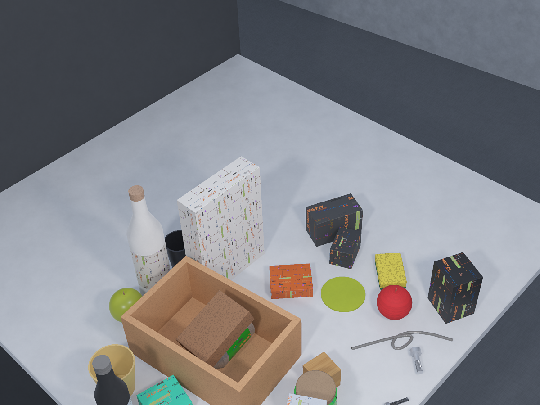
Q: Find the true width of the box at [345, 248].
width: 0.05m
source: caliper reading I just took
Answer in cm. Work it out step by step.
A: Physical span ≈ 5.0 cm, as given
There's nothing to calculate: the width is 5.0 cm.
